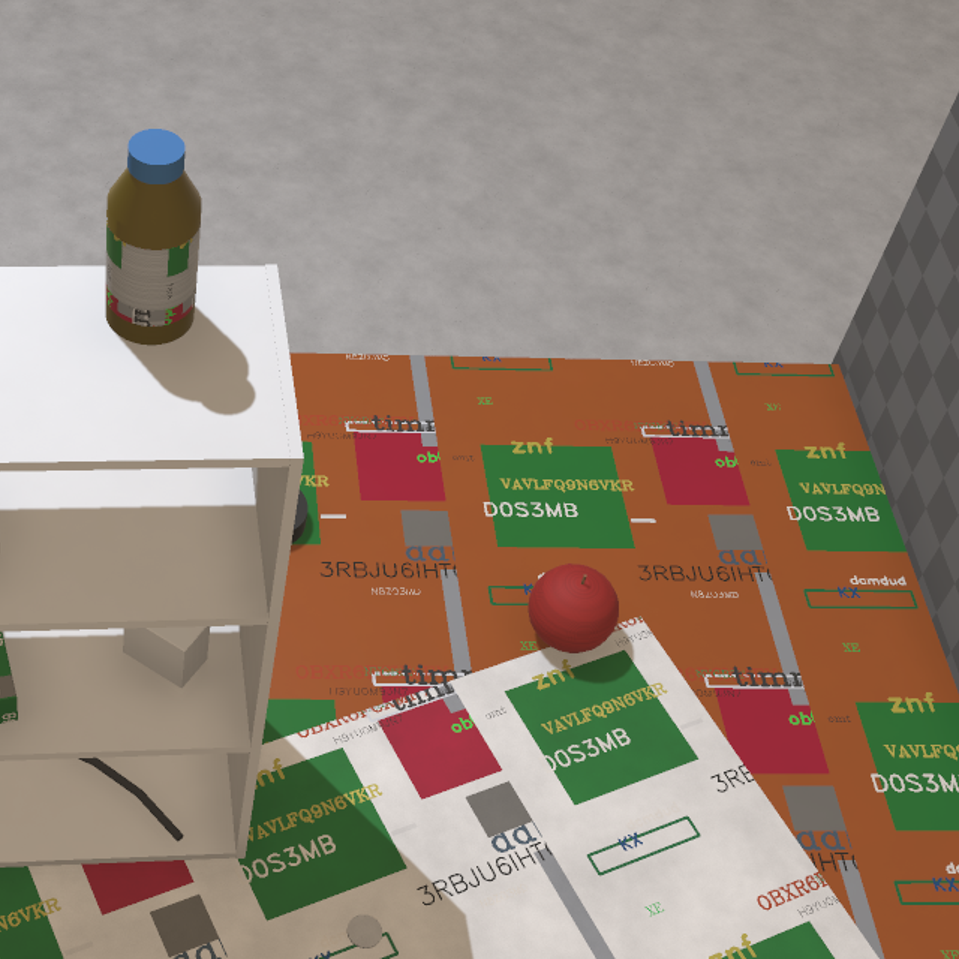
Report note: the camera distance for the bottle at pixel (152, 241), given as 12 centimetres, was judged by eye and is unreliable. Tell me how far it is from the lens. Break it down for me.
Real size ≈ 4.9 cm
Edge pixels: (106, 235), (197, 237)
Apparent size = √((197 - 106)² + (237 - 235)²) = 91 px
Focal length ≈ 1730 px
Depth = focal length × real size / apparent size = 1730 × 4.9 / 91 = 93.2 cm
